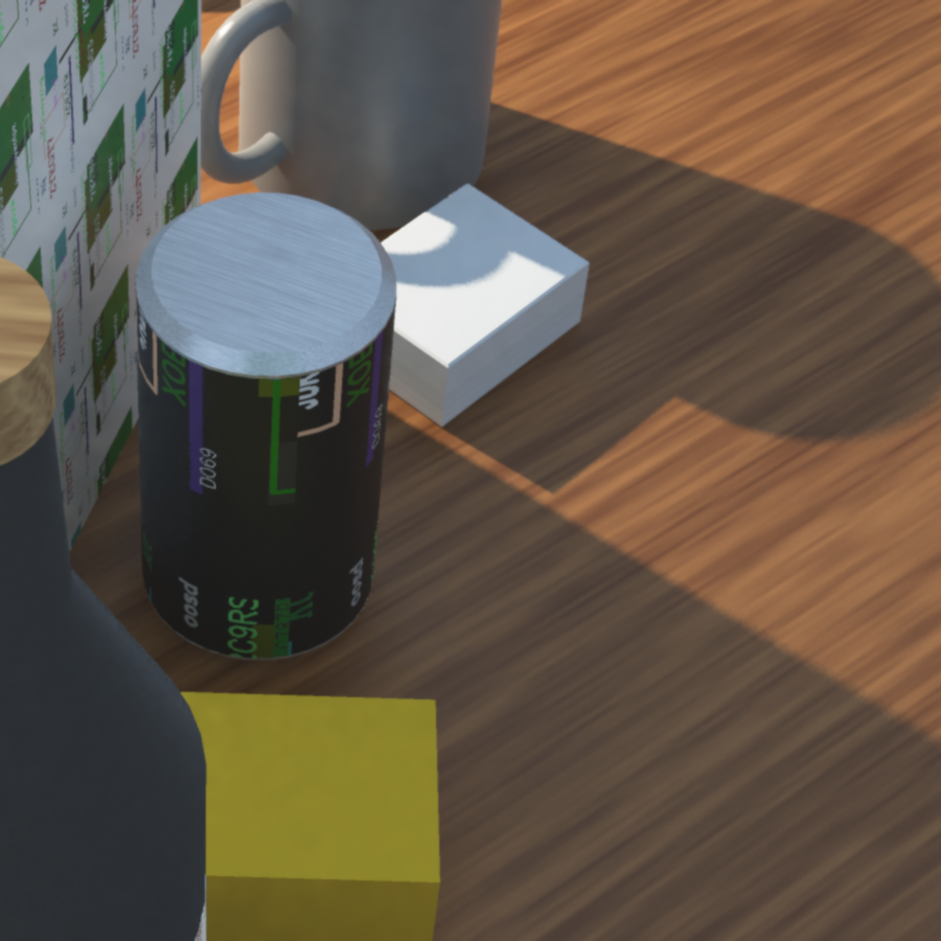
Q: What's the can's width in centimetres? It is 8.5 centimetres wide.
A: 8.5 centimetres
